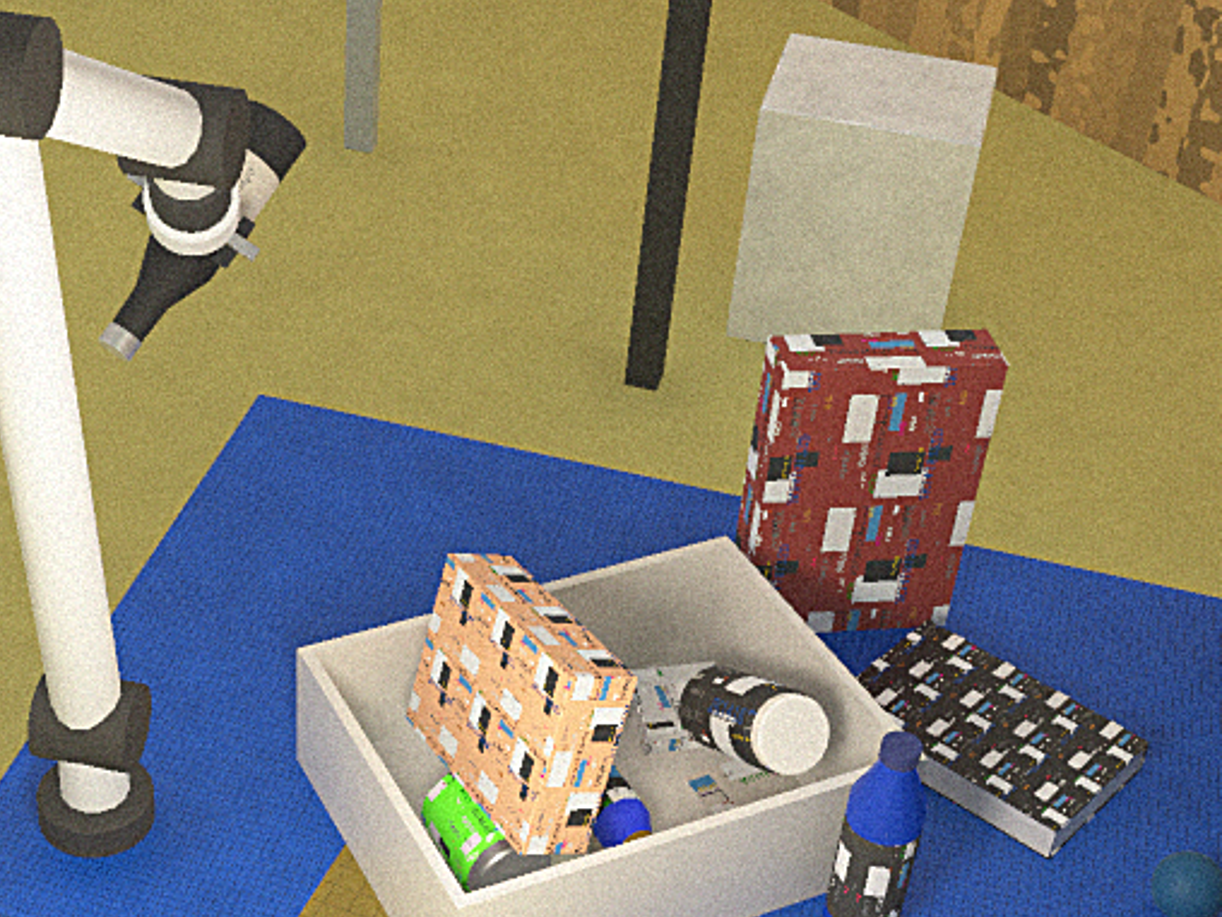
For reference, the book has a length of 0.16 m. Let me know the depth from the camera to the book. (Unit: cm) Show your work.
Real size ~ 16.0 cm (from the question)
Edges: (871, 664), (1106, 805)
Size in the image = sqrt((1106 - 871)**2 + (805 - 664)**2) = 274 px
Focal length ~ 2160 px
Depth = focal length * real size / size in the image = 2160 * 16.0 / 274 = 126.1 cm
